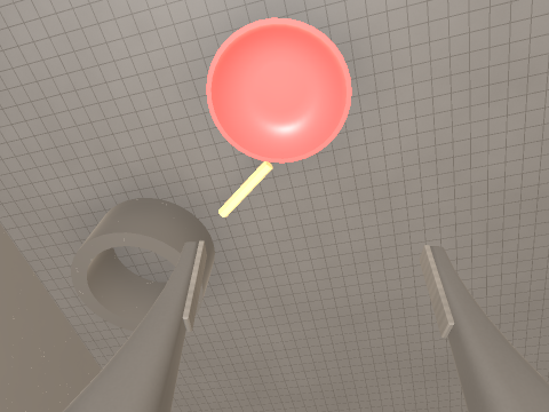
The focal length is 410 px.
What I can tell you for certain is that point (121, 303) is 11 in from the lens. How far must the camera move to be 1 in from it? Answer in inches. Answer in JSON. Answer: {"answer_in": 10}
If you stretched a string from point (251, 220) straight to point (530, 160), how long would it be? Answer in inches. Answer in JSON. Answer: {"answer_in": 6.8}
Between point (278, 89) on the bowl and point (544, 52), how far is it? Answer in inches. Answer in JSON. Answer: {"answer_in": 5.4}
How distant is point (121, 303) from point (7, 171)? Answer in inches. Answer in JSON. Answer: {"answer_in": 4.4}
